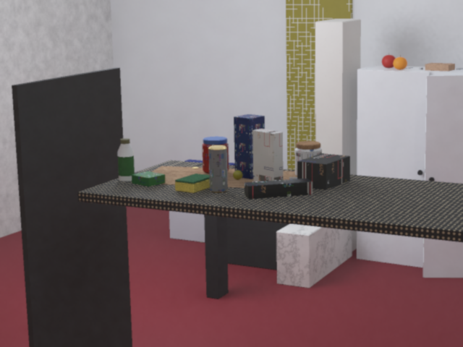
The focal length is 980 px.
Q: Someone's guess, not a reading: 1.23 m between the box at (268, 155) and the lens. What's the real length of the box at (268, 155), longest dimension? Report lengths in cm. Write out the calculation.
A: Depth ~ 289.6 cm
Edge pixels: (267, 129), (268, 180)
Apparent span = sqrt((268 - 267)**2 + (180 - 129)**2) = 51 px
Real span = depth * apparent span / focal length = 289.6 * 51 / 980 = 15.1 cm
